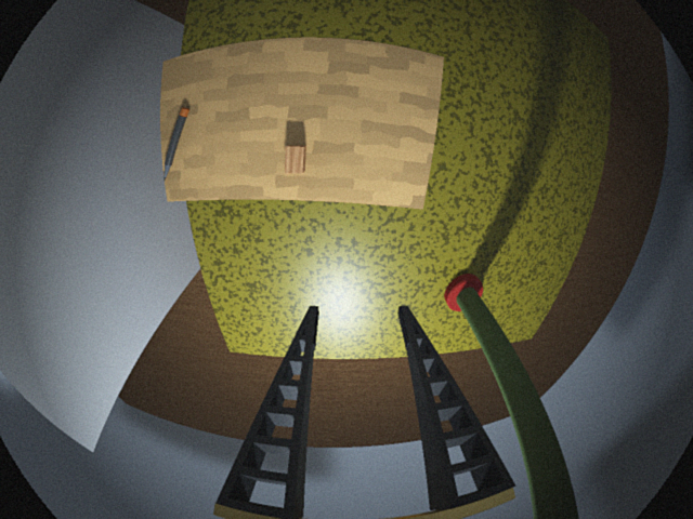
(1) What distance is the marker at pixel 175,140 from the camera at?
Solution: 11.5 inches.
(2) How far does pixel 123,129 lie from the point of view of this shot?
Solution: 14.7 inches.
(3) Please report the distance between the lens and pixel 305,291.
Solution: 18.4 inches.
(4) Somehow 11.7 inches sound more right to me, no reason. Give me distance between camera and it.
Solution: 18.4 inches.
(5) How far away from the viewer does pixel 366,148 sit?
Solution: 13.4 inches.
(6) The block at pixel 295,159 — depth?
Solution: 12.4 inches.
